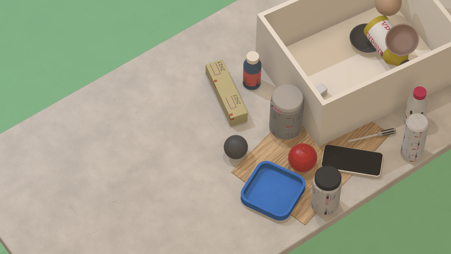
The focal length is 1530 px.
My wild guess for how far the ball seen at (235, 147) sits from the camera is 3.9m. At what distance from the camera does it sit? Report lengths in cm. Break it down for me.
Real span: about 5.6 cm
Edge pixels: (223, 147), (247, 147)
Span in the image = 247 - 223 = 24 px
Depth = focal length * real span / span in the image = 1530 * 5.6 / 24 = 357.0 cm
